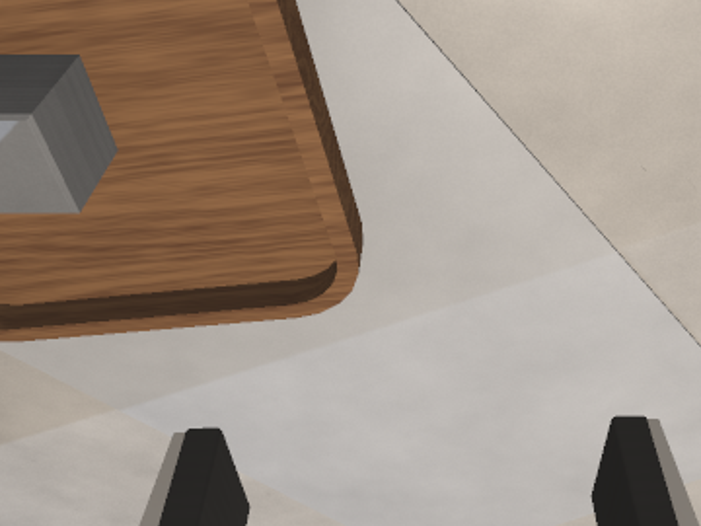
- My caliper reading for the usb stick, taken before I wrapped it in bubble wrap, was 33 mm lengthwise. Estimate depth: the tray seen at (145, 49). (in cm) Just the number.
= 18.5
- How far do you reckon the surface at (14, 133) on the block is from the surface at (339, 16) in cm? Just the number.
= 8.1
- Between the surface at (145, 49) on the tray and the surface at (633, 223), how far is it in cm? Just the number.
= 15.1
